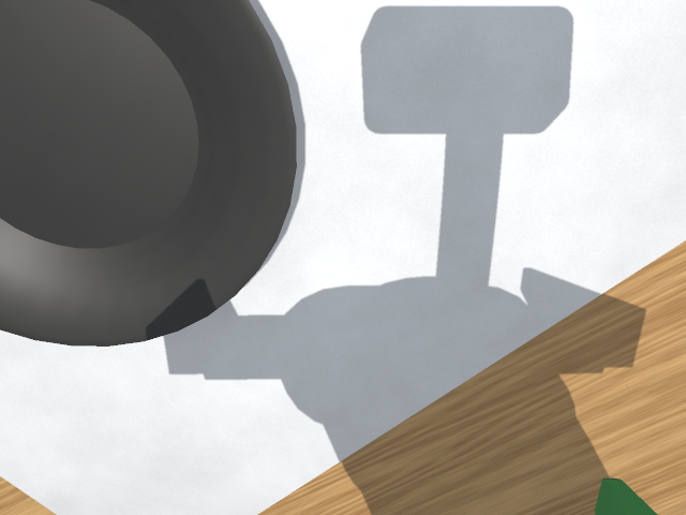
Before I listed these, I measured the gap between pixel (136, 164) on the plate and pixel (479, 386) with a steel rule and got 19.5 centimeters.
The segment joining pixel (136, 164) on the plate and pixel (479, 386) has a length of 19.5 centimeters.
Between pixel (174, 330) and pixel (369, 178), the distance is 10.7 centimeters.
